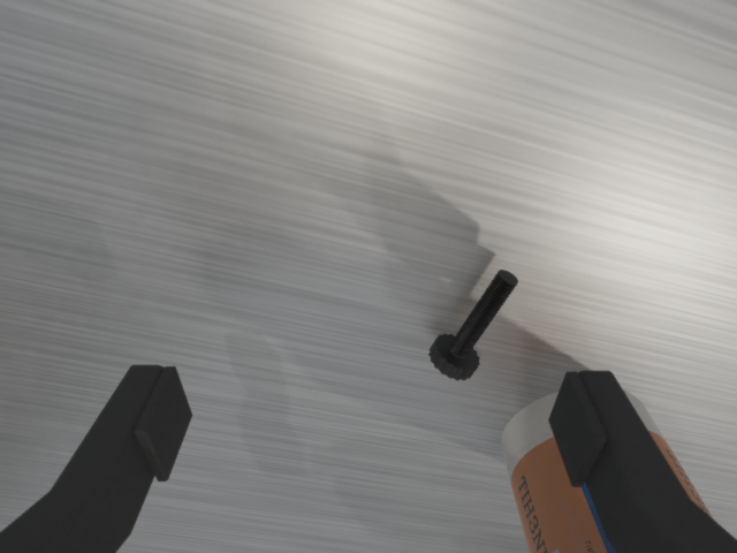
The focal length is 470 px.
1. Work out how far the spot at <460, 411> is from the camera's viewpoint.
Around 162 millimetres.
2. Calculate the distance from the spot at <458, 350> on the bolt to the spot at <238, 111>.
Around 84 millimetres.
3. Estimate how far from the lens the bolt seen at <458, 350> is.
Around 132 millimetres.
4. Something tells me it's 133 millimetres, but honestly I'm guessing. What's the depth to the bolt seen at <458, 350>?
Around 132 millimetres.
